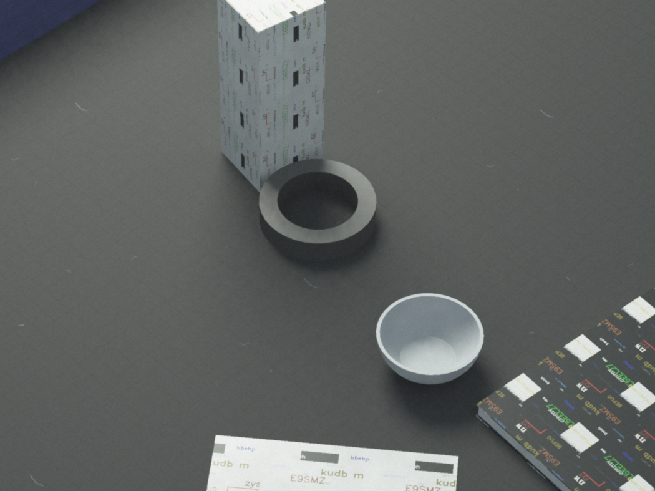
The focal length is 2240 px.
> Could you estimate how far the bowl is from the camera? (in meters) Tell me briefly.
It's about 2.01 meters away.
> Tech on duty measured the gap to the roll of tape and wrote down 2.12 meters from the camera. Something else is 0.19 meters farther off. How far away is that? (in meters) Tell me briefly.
It works out to 2.31 meters.
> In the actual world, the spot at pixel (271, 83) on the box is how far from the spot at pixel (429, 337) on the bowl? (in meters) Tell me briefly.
It comes to 0.28 meters.
